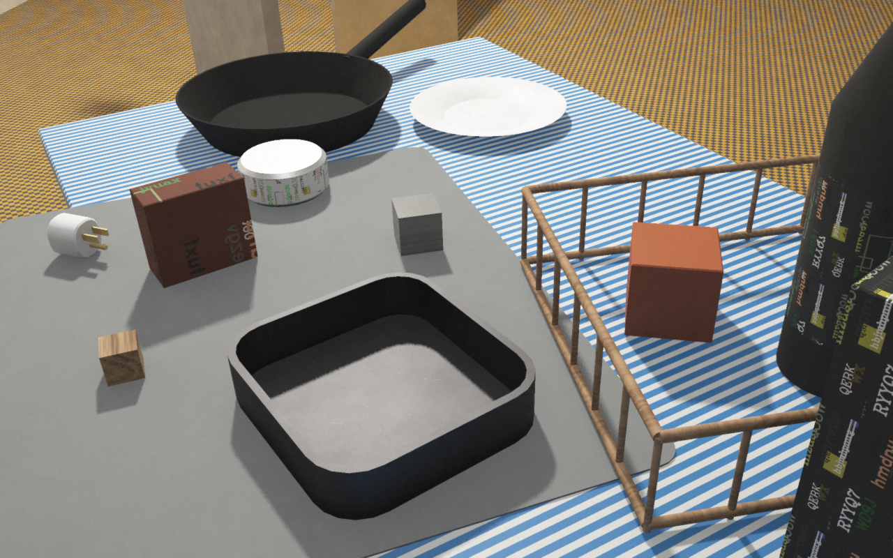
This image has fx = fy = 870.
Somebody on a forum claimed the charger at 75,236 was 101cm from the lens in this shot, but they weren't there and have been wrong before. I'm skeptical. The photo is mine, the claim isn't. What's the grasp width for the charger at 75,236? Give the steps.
Depth ≈ 73.6 cm
Endpoints: (47, 230), (100, 240)
Span in the image = √((100 - 47)² + (240 - 230)²) = 54 px
Actual span = depth × span in the image / focal length = 73.6 × 54 / 870 = 4.6 cm
